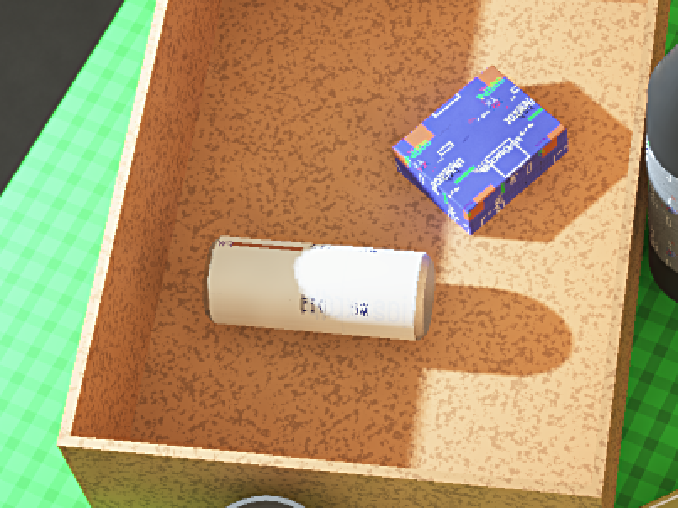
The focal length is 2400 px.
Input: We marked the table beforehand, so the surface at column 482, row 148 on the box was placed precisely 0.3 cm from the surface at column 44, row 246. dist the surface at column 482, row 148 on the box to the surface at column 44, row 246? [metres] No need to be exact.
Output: Roughly 0.3 metres. The 0.3 cm figure must have the wrong number or unit.
